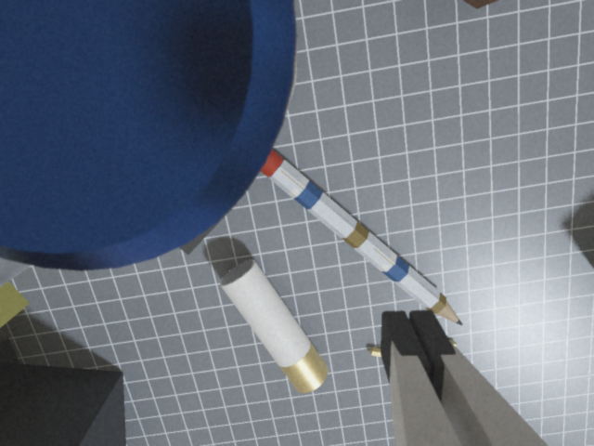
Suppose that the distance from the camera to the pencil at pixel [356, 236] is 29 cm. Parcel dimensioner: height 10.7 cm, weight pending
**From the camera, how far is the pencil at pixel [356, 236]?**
Using the given value, 29 cm.

